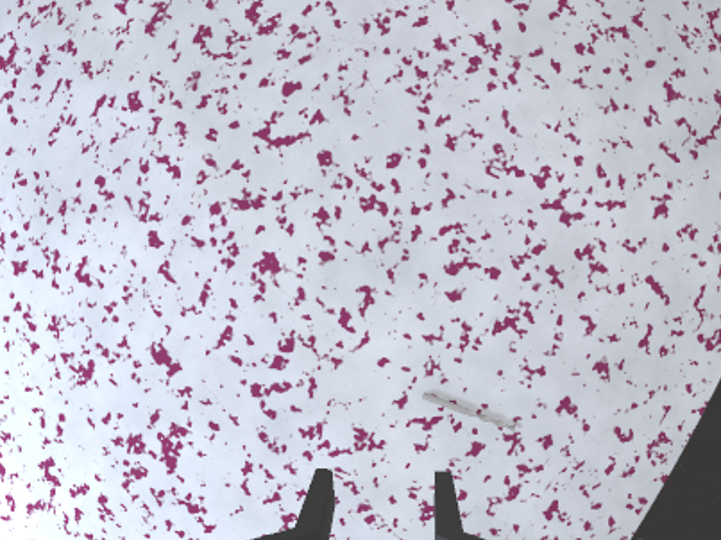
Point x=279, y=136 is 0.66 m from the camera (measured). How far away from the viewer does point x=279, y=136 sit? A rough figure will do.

0.66 m.

